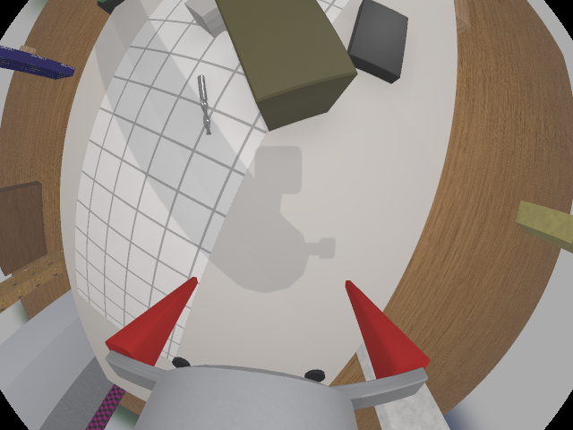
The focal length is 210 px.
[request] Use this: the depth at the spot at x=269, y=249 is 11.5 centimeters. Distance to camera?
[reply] 11.5 centimeters
